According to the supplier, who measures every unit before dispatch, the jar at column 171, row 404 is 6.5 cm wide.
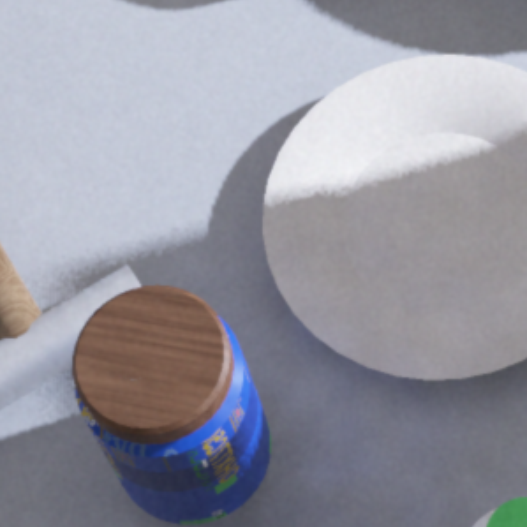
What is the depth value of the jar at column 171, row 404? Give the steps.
True span = 6.5 cm (from the question)
Edge pixels: (94, 436), (249, 373)
Span in pixels = √((249 − 94)² + (436 − 373)²) = 167 px
Focal length ≈ 2400 px
Depth = focal length × true span / span in pixels = 2400 × 6.5 / 167 = 93.4 cm
